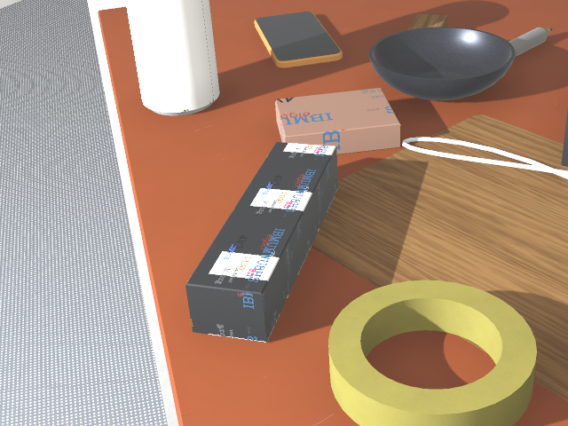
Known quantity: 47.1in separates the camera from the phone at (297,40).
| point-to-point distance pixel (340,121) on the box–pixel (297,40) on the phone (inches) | 12 |
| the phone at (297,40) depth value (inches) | 47.1 |
